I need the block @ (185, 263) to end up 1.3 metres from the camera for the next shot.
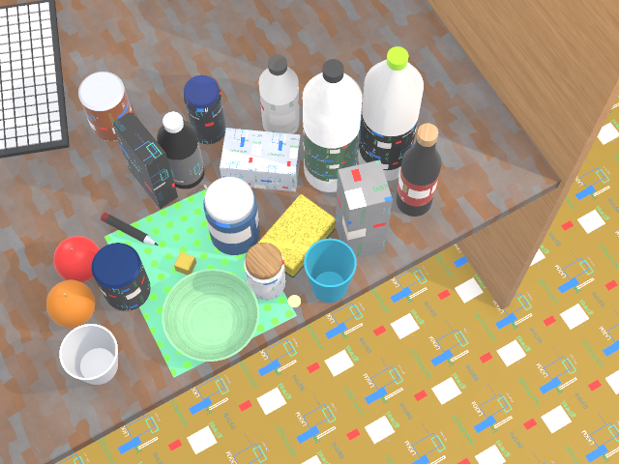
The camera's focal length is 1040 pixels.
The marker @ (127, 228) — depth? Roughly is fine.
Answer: ~1.7 metres
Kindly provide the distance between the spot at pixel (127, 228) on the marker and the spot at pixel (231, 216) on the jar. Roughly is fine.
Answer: ~0.2 metres
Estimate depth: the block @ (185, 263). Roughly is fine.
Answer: ~1.6 metres
